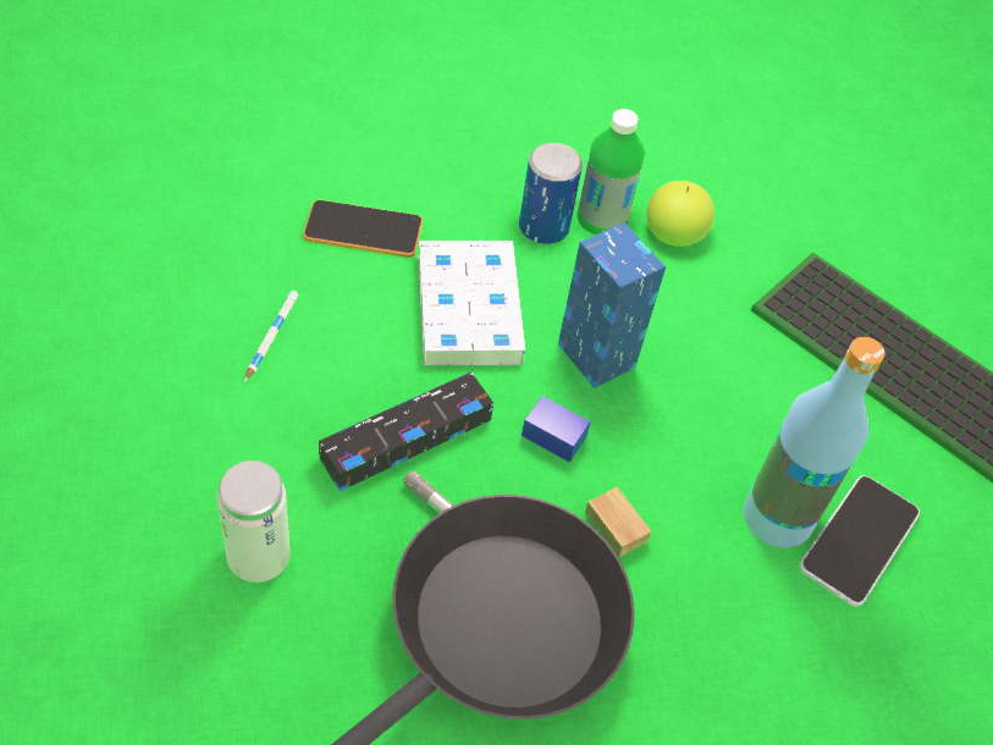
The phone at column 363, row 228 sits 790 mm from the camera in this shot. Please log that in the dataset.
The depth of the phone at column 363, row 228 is 790 mm.
